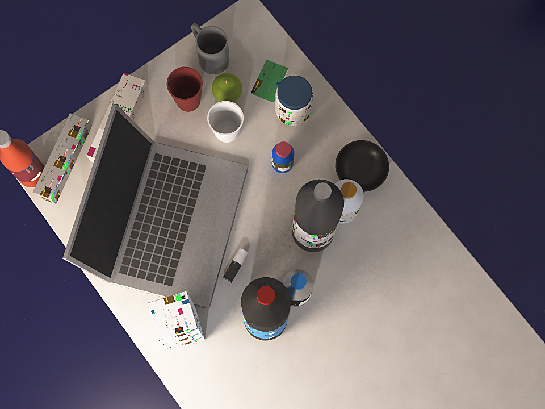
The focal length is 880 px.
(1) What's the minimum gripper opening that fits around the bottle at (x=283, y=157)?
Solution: Around 4 centimetres
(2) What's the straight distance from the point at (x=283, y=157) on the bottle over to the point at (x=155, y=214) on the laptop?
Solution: Around 29 centimetres
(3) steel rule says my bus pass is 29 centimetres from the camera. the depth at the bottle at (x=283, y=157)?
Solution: Around 178 centimetres
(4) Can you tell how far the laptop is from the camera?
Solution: Around 182 centimetres
